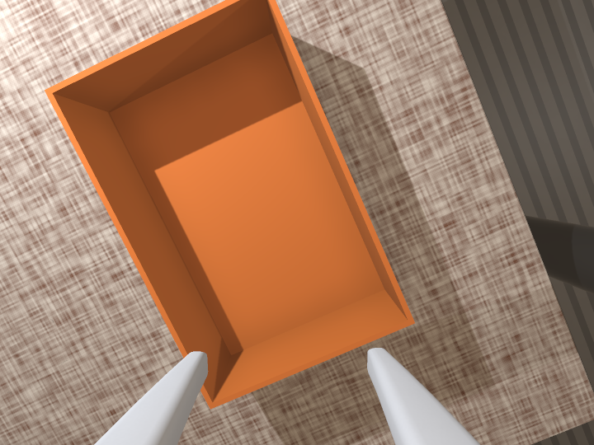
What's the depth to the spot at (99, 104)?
342 mm
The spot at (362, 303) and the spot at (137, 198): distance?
254 mm
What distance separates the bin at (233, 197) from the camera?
381 mm
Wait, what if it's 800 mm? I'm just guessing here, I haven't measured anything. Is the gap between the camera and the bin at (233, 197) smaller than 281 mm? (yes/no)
no
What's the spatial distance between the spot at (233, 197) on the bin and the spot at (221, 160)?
41 mm
